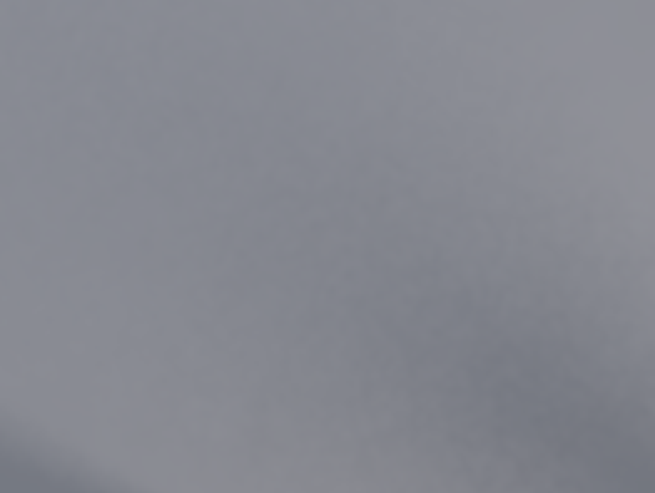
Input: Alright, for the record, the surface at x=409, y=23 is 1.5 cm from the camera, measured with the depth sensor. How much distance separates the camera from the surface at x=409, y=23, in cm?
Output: It looks closer to 21.3 cm, so I'd double-check that 1.5 cm.
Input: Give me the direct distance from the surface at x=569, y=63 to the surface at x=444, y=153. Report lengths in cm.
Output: 3.1 cm.
